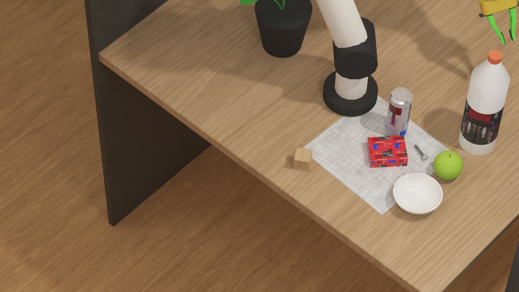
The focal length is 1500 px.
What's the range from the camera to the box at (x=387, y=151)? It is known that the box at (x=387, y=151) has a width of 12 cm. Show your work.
True size ~ 12.0 cm (from the question)
Opposite edges: (368, 152), (406, 150)
Apparent size = sqrt((406 - 368)**2 + (152 - 150)**2) = 38 px
Distance = focal length * true size / apparent size = 1500 * 12.0 / 38 = 473.7 cm
